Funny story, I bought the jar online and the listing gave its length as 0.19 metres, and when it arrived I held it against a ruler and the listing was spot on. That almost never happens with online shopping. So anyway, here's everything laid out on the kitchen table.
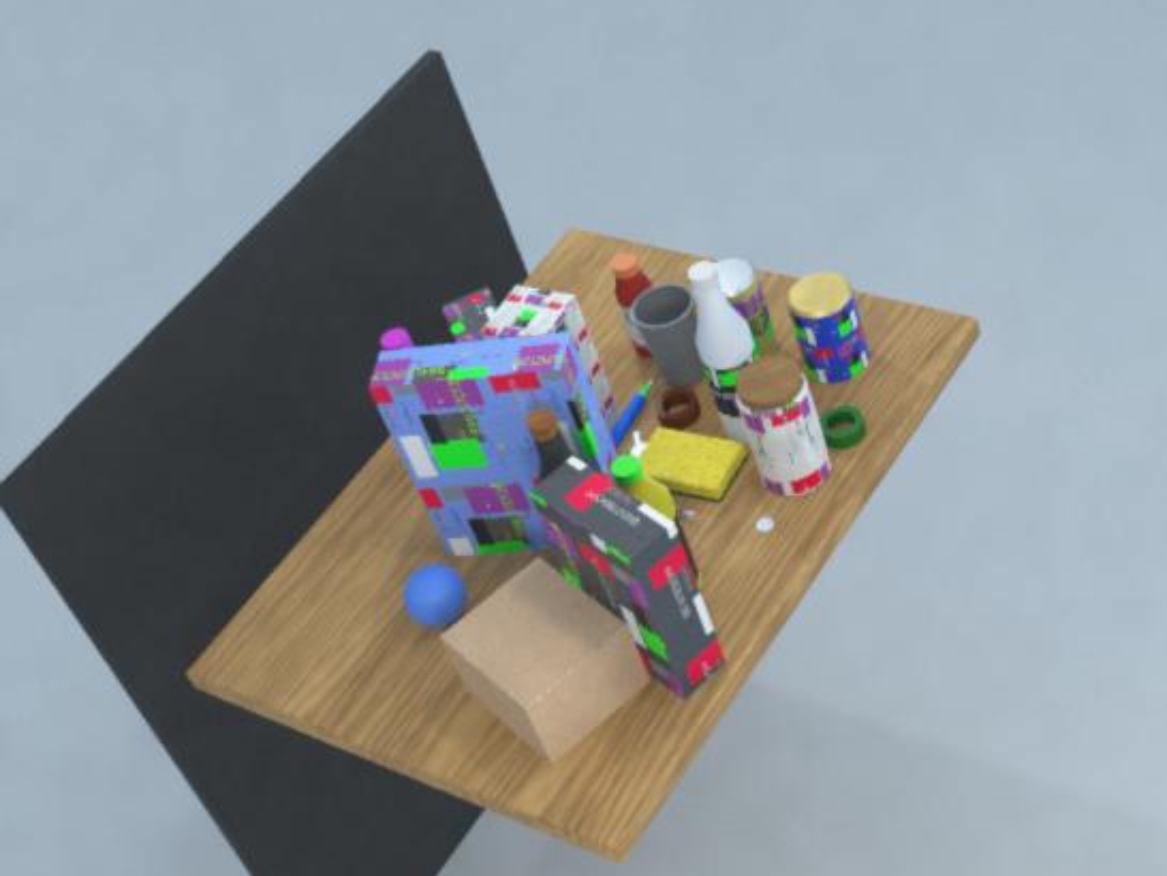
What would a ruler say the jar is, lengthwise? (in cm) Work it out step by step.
True size ~ 19.0 cm (from the question)
Answer: 19.0 cm
